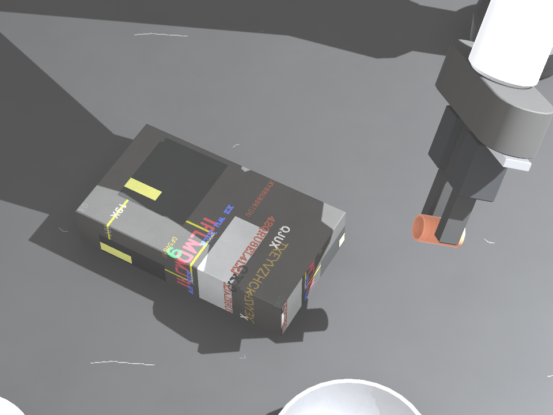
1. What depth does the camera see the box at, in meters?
About 1.036 m from the camera.
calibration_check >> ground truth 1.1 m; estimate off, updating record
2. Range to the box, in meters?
Depth: 1.1 m.
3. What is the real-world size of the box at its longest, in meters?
It's 0.192 m long.
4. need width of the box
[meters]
0.112 m
